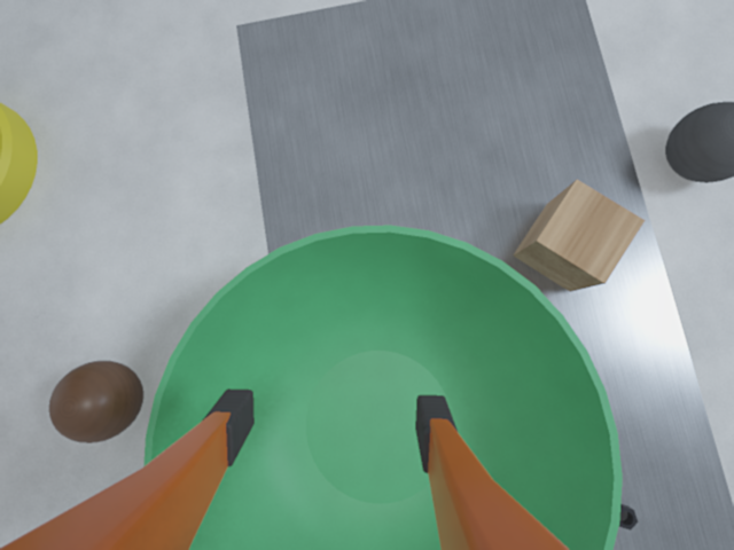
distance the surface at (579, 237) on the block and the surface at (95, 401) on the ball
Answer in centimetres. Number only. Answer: 23.6
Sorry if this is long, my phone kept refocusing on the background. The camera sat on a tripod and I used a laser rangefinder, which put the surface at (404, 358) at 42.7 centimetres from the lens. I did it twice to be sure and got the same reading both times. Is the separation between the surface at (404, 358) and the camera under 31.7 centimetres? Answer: no
